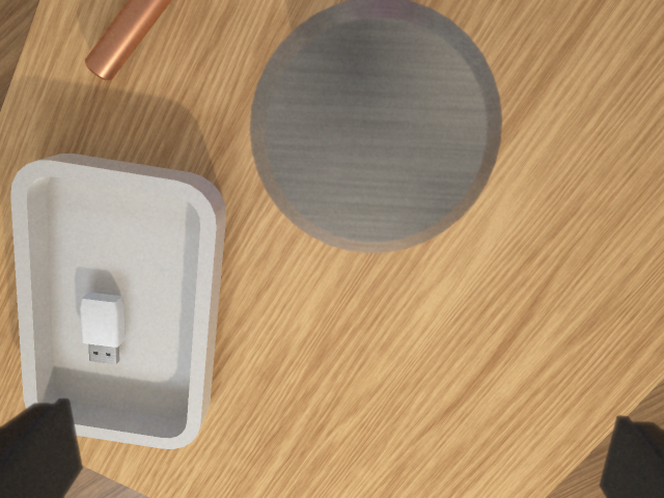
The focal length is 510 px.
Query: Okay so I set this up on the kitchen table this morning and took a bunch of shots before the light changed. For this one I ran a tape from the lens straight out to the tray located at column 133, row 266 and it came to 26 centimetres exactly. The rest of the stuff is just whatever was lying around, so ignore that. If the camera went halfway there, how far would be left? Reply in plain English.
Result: Going by the figure you gave, it's 13 centimetres.
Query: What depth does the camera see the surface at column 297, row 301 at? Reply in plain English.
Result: The z-distance from the camera to the surface at column 297, row 301 is 26.6 centimetres.
